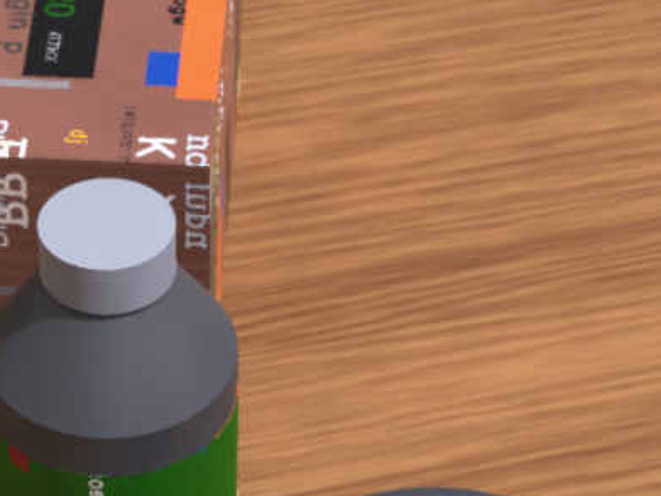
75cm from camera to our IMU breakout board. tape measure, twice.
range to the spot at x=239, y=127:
91.7cm
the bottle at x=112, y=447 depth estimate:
70.8cm
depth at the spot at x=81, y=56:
80.6cm
